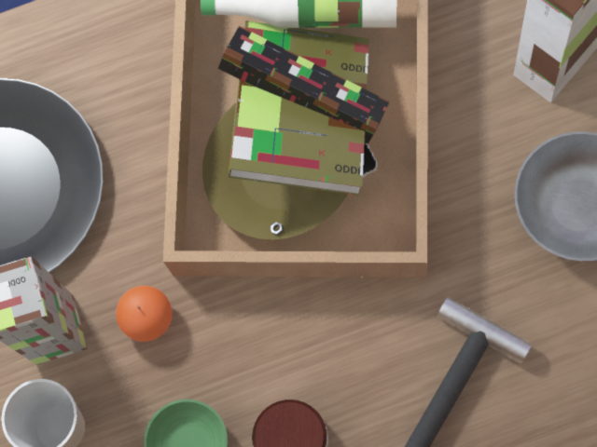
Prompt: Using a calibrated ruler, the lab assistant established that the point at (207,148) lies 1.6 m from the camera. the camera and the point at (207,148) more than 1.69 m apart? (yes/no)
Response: no

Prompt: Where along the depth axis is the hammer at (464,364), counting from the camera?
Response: 1.51 m

